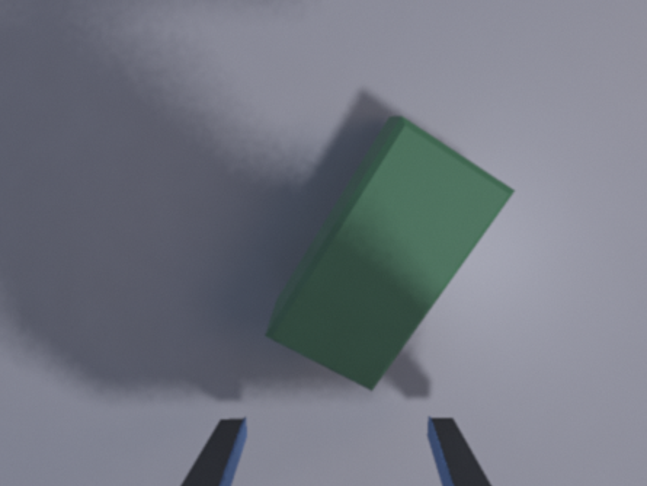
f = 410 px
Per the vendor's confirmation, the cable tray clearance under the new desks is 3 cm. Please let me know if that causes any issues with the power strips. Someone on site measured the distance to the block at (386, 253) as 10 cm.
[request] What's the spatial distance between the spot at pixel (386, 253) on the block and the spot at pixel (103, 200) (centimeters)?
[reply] 8.4 centimeters
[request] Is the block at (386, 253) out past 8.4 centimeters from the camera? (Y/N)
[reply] Y
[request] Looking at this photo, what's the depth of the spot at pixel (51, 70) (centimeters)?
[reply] 11.5 centimeters.
